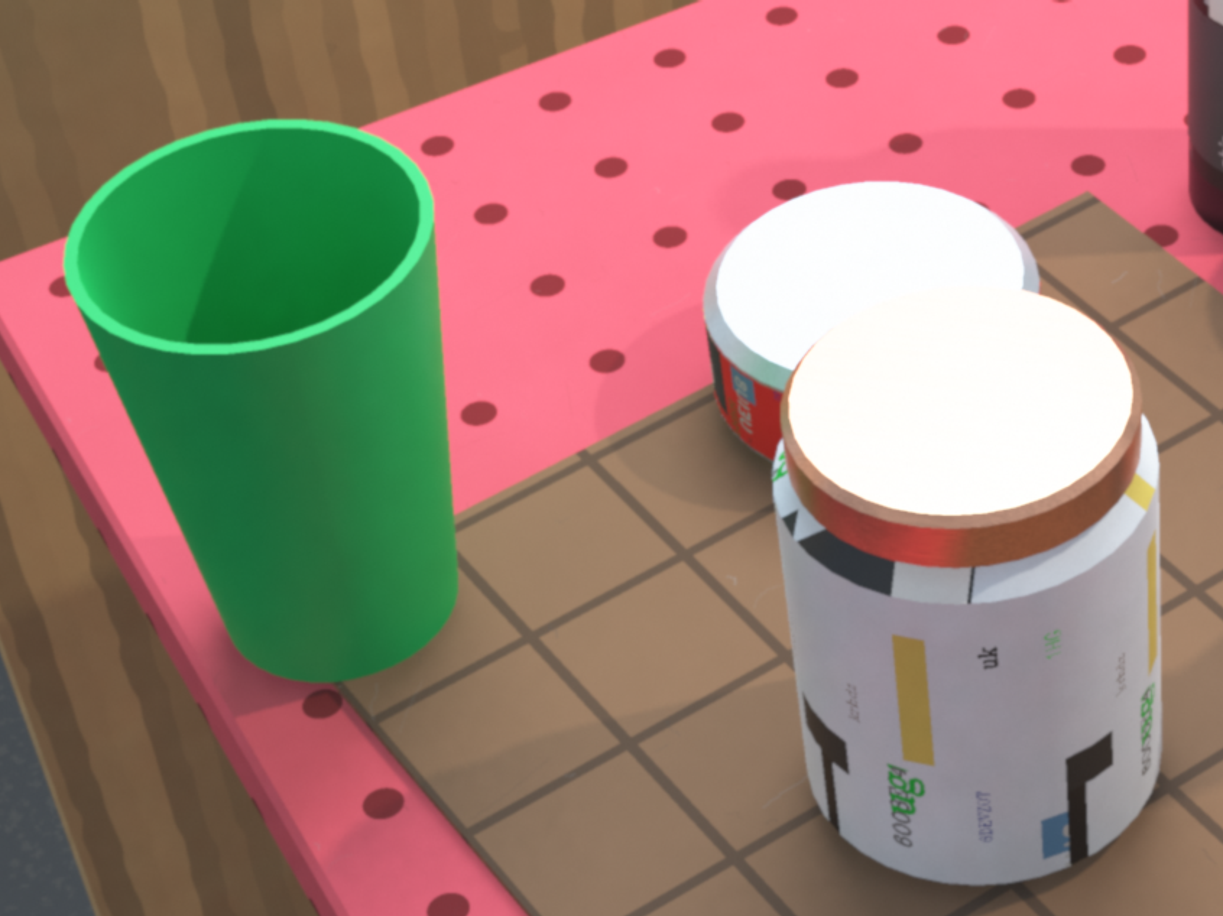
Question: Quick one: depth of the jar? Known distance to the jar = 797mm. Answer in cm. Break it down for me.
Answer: Distance = 79.7 cm (given)
So the depth is 79.7 cm.
